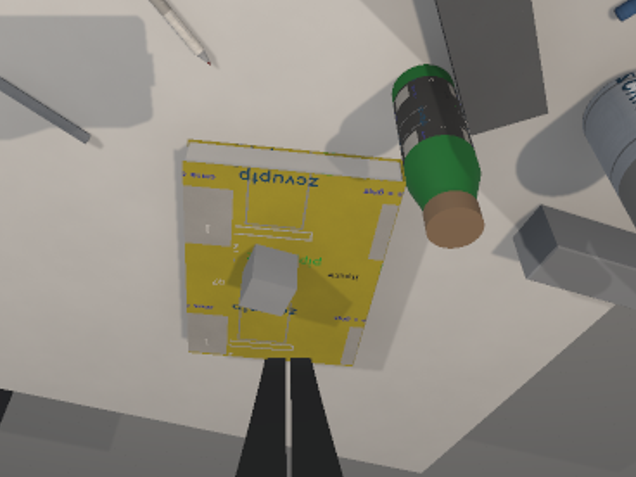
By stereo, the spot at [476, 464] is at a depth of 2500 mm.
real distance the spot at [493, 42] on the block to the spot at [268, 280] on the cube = 233 mm.
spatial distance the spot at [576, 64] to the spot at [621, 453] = 2419 mm.
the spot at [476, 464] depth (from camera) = 2500 mm.
